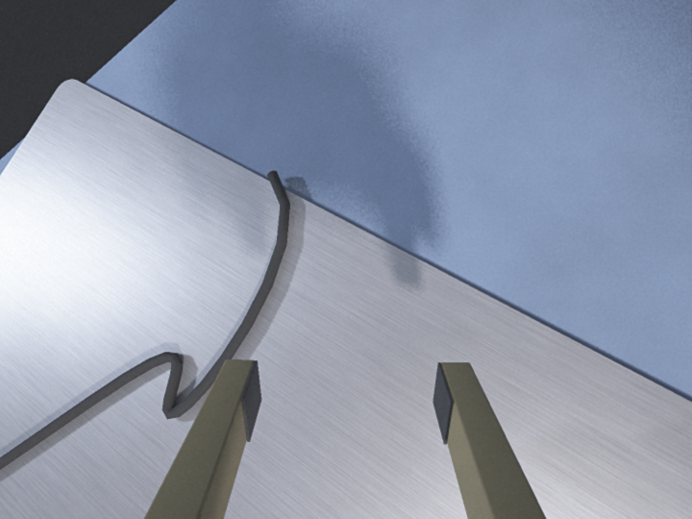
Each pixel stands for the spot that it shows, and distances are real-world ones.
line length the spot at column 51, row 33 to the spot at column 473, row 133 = 1899 mm.
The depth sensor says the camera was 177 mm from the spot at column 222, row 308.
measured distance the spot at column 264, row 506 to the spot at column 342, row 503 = 33 mm.
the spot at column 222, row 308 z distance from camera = 177 mm.
